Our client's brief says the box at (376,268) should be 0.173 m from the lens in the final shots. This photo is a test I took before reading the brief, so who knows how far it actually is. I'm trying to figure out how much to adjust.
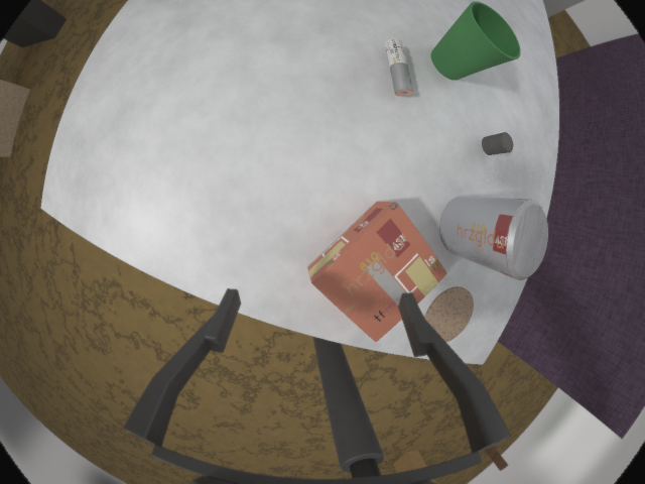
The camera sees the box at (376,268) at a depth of 0.196 m.
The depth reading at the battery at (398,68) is 0.194 m.
